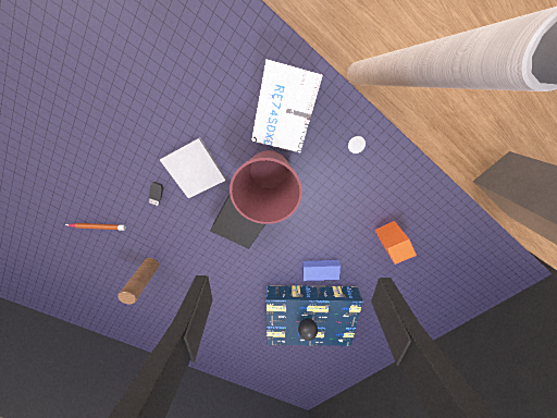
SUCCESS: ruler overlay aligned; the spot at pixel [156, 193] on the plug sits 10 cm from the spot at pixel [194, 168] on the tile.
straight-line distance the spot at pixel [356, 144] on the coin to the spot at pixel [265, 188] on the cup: 18 cm
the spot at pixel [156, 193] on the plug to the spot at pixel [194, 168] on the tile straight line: 10 cm
